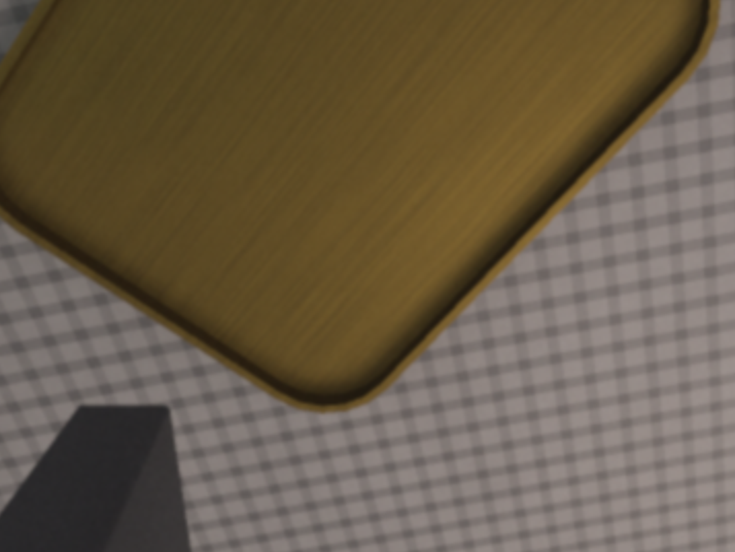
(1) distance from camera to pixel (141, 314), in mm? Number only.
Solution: 397
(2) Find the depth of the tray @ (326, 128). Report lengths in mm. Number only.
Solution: 355
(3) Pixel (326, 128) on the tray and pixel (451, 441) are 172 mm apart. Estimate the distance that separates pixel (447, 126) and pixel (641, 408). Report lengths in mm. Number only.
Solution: 177
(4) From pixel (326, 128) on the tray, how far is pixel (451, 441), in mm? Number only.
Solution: 172
